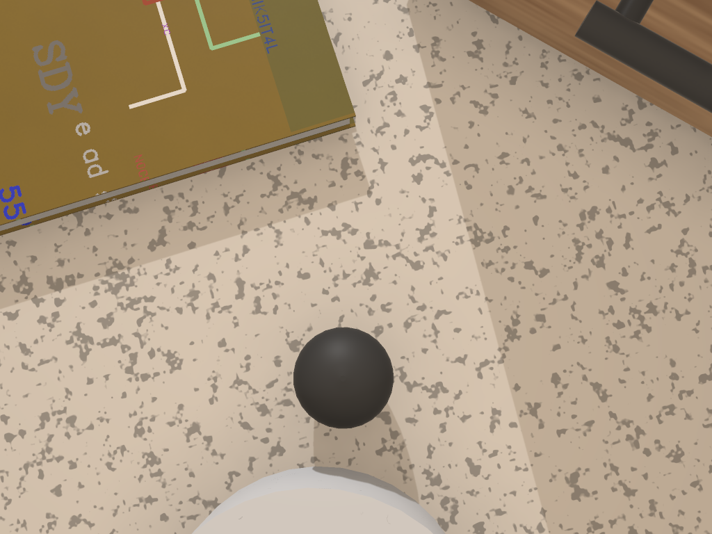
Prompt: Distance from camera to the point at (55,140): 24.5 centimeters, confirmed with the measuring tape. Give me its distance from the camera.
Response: 24.5 centimeters

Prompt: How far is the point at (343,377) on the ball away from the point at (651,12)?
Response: 13.7 centimeters

